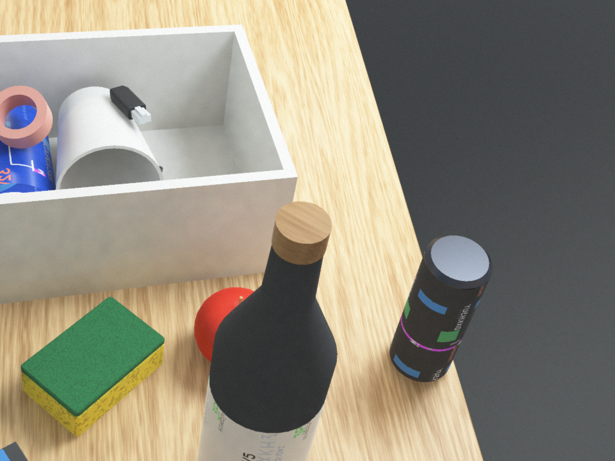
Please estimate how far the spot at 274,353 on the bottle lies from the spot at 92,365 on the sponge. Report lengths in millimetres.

238 mm

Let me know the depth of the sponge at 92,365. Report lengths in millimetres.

751 mm

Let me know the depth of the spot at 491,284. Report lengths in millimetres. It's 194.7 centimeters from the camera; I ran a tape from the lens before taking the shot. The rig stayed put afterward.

1947 mm

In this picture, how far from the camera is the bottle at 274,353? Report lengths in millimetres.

527 mm

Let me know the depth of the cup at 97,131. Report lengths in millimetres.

774 mm

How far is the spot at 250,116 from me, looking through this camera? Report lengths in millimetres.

830 mm

